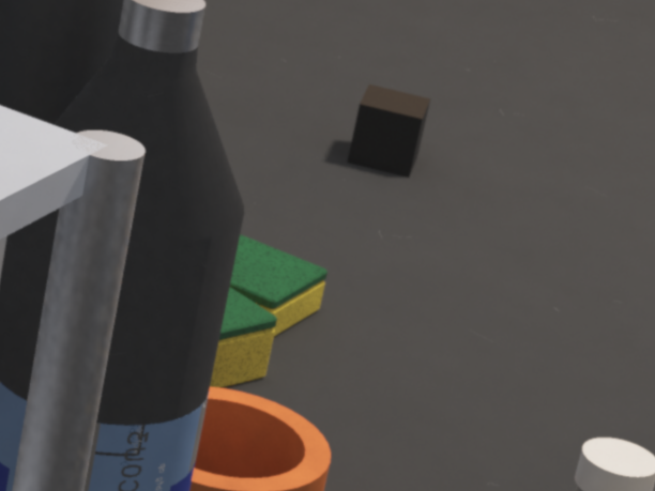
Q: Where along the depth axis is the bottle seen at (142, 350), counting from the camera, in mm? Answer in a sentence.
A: The camera sees the bottle seen at (142, 350) at a depth of 967 millimetres.
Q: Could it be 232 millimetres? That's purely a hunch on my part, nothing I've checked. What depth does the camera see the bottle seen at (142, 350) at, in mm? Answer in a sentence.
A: The distance from the camera to the bottle seen at (142, 350) is 967 millimetres.
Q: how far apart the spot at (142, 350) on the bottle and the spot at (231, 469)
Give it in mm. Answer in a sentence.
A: The direct distance between the spot at (142, 350) on the bottle and the spot at (231, 469) works out to 308 millimetres.
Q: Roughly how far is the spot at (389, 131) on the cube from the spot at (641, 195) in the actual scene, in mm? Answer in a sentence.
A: A straight line from the spot at (389, 131) on the cube to the spot at (641, 195) would be 186 millimetres long.
